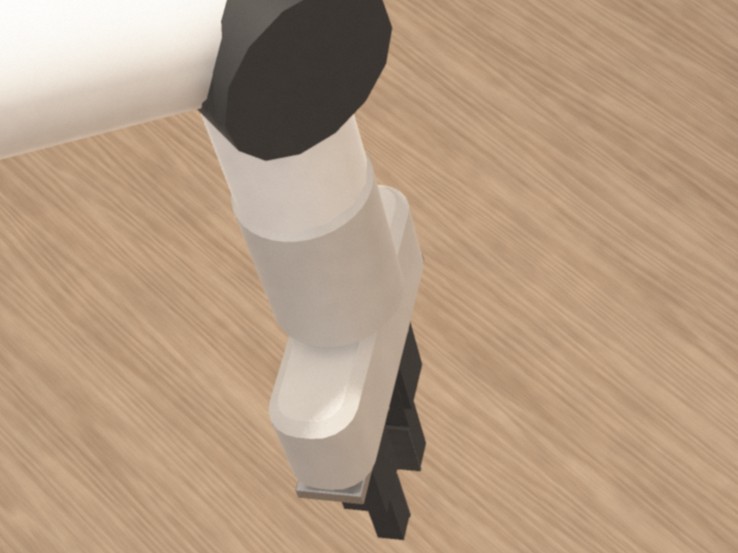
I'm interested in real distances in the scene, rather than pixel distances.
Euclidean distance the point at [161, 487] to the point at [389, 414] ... 48.9 inches
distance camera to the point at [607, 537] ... 70.7 inches
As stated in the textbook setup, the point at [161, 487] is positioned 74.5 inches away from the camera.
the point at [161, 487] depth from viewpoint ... 74.5 inches
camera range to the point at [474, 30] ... 91.4 inches
